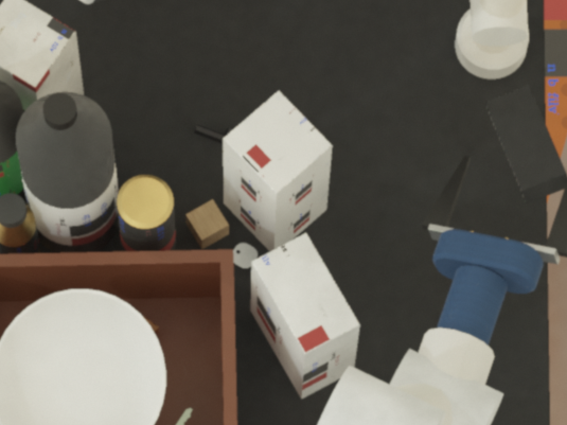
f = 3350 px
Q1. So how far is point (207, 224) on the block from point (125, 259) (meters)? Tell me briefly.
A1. Just about 0.13 meters.

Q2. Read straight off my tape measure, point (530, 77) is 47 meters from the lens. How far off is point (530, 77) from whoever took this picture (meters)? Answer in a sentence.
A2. It looks closer to 3.32 meters, so I'd double-check that 47 meters.

